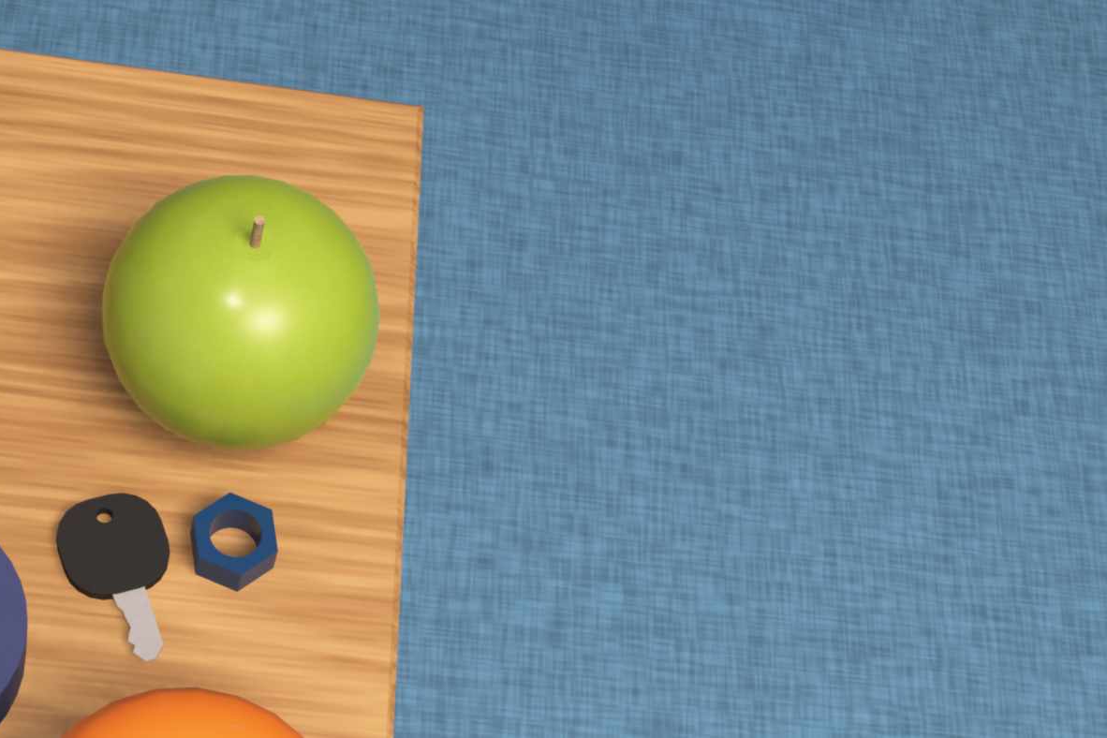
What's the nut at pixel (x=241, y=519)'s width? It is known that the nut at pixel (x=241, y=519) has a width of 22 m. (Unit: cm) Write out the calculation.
22 m can't be right, so I'll go by the picture.
Distance ≈ 55.2 cm
Opposite edges: (192, 524), (275, 559)
Size in the image = √((275 − 192)² + (559 − 524)²) = 90 px
Focal length ≈ 2290 px
Real size = distance × size in the image ÷ focal length = 55.2 × 90 ÷ 2290 = 2.2 cm
